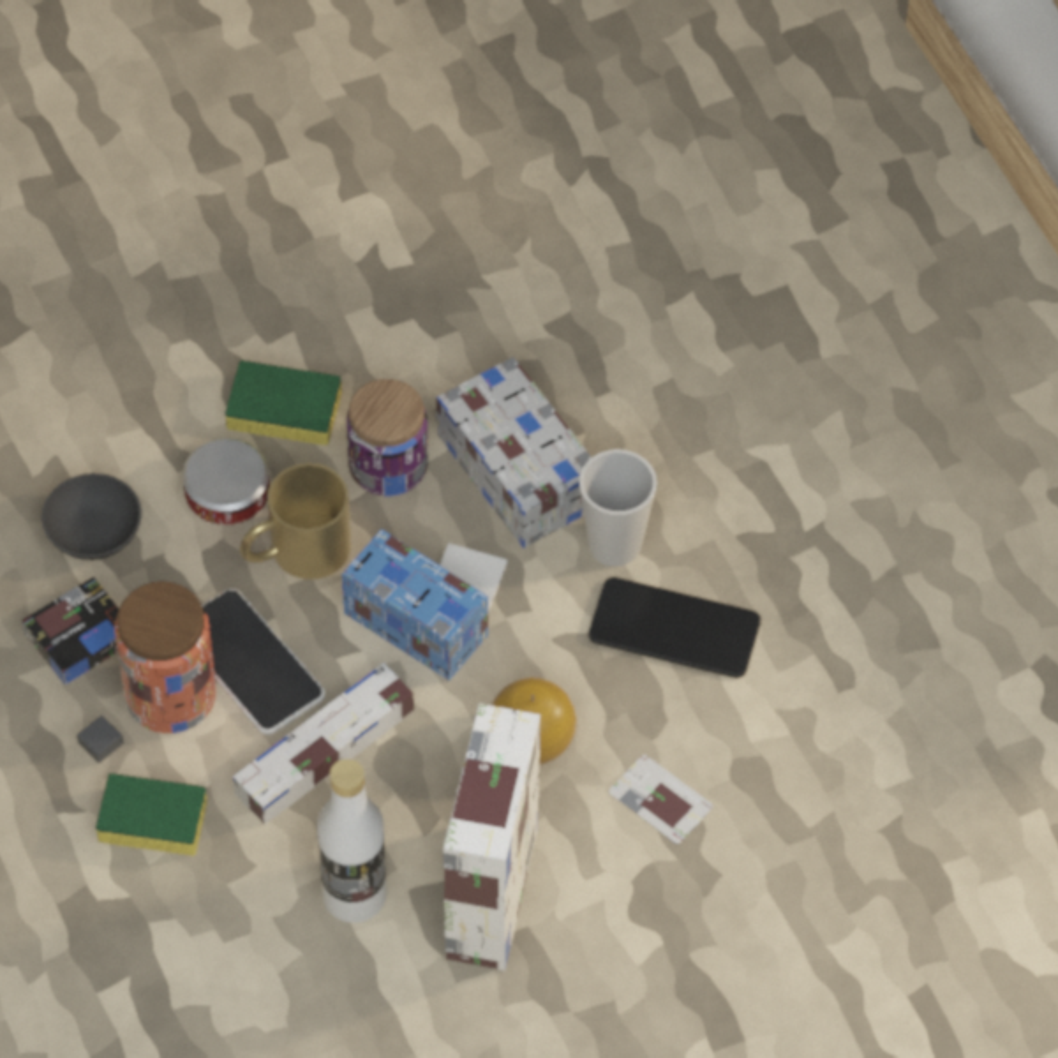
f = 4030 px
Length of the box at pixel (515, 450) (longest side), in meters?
About 0.17 metres

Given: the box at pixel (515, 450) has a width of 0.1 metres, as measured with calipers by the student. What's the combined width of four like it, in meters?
0.4 metres

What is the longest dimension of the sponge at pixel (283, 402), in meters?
About 0.1 metres

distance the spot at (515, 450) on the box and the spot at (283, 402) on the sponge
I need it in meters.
About 0.24 metres

